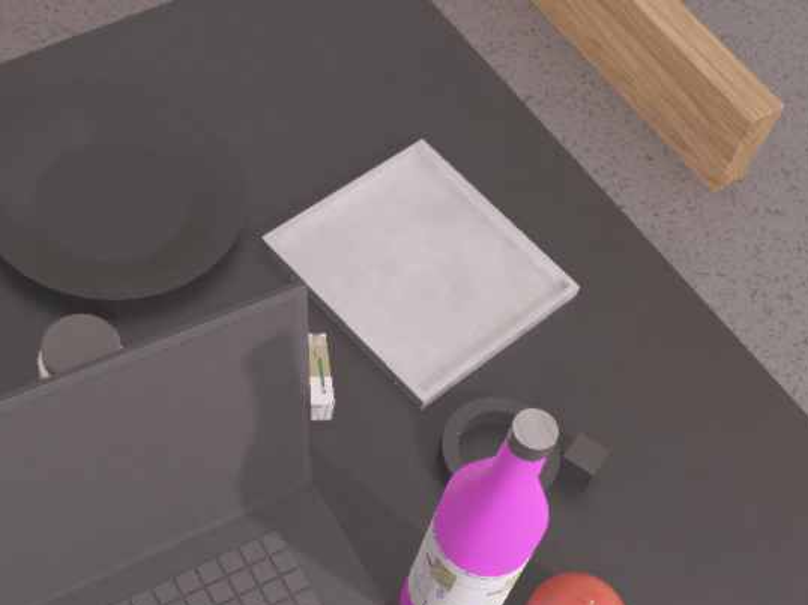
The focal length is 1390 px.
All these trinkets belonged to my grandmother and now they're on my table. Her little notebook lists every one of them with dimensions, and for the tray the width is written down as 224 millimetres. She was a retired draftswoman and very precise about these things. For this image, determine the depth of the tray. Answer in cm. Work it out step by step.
Physical size: about 22.4 cm (as stated)
Edge pixels: (342, 188), (501, 350)
Apparent size = sqrt((501 - 342)^2 + (350 - 188)^2) = 227 px
Depth = focal length * physical size / apparent size = 1390 * 22.4 / 227 = 137.2 cm
